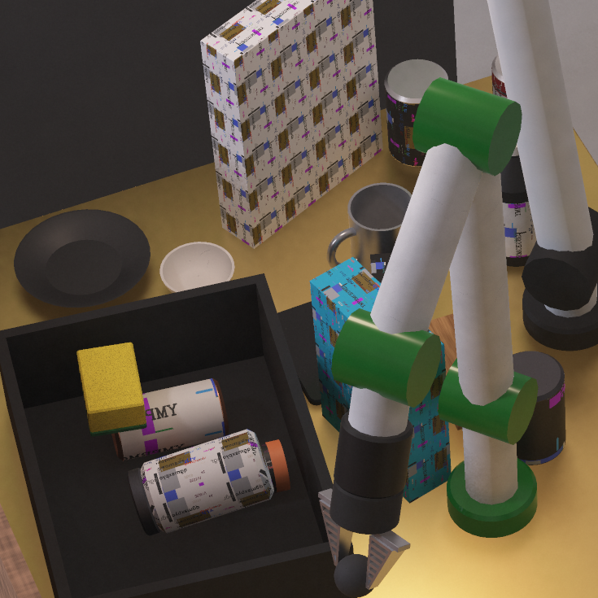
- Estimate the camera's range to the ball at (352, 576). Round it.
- Approximately 3.5 m.
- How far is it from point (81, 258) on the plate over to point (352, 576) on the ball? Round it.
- Approximately 0.8 m.
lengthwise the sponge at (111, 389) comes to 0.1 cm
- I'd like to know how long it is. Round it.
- Roughly 0.1 m. The 0.1 cm figure must have the wrong number or unit.
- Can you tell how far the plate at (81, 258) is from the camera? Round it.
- Approximately 4.1 m.
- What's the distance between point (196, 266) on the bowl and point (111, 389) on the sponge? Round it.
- Approximately 0.3 m.
